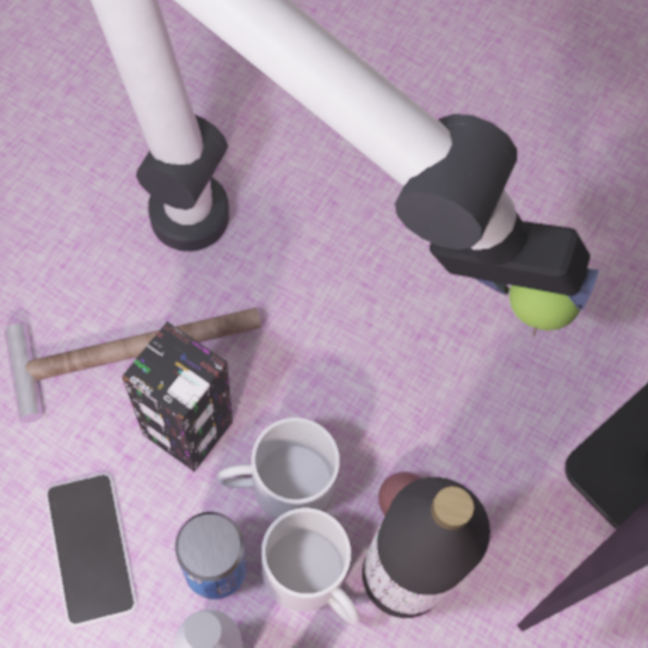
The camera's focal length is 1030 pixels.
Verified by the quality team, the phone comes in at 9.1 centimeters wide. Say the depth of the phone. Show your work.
Physical size = 9.1 cm (as stated)
Opposite edges: (56, 556), (124, 543)
Apparent size = √((124 − 56)² + (556 − 543)²) = 69 px
Depth = focal length × physical size / apparent size = 1030 × 9.1 / 69 = 135.8 cm
